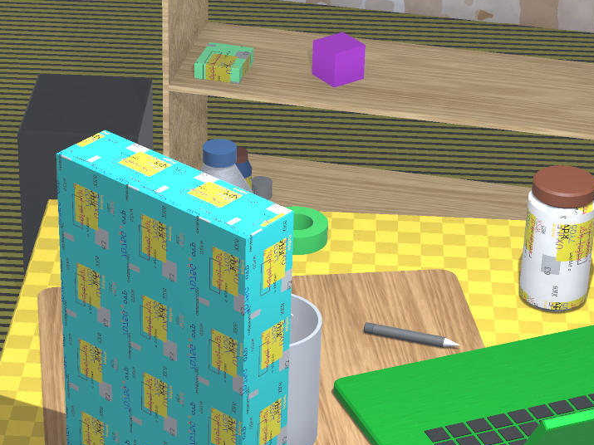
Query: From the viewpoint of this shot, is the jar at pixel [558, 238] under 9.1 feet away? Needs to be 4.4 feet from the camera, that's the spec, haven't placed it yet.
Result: yes
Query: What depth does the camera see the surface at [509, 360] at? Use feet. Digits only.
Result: 5.7
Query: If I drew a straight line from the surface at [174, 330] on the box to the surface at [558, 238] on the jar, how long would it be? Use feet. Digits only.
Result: 1.5
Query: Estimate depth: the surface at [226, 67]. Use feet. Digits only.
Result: 10.1
